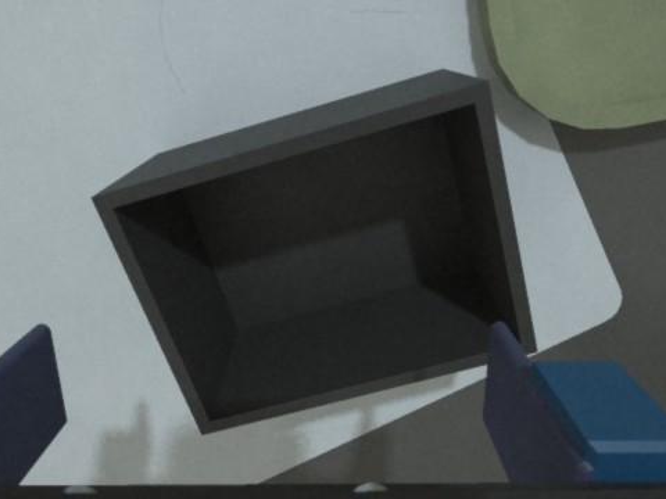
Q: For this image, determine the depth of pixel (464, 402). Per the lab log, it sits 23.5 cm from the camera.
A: 23.5 cm
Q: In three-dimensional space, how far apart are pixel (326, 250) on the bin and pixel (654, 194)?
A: 12.3 cm
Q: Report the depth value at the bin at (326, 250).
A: 20.6 cm
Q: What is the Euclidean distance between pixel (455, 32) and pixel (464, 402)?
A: 14.8 cm
